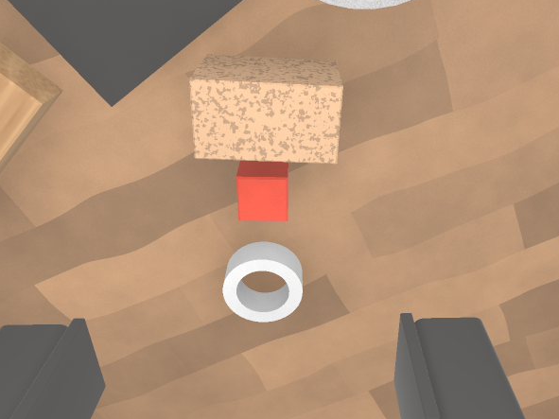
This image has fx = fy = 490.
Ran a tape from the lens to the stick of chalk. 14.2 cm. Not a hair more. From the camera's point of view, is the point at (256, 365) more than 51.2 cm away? No.
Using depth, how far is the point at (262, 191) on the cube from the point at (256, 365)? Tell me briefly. 15.8 cm or so.
